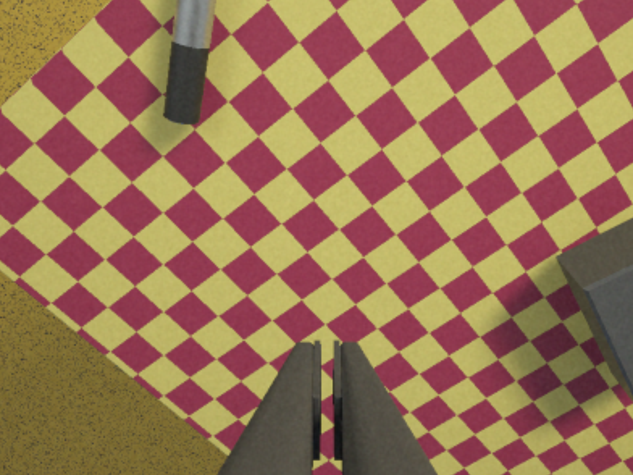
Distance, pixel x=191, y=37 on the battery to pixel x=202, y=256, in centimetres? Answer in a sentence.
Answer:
The Euclidean distance from pixel x=191, y=37 on the battery to pixel x=202, y=256 measures 7.4cm.
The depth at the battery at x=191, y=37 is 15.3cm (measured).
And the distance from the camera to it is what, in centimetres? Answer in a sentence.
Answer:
The camera sees the battery at x=191, y=37 at a depth of 15.3cm.
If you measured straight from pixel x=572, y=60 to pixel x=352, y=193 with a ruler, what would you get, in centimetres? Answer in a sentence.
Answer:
Measured point to point, pixel x=572, y=60 and pixel x=352, y=193 are 7.8cm apart.
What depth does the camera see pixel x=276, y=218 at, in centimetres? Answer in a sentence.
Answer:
The camera is separated from pixel x=276, y=218 by 18.9cm.
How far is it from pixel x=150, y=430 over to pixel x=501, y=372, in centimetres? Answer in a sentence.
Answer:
A straight line from pixel x=150, y=430 to pixel x=501, y=372 would be 108.8cm long.
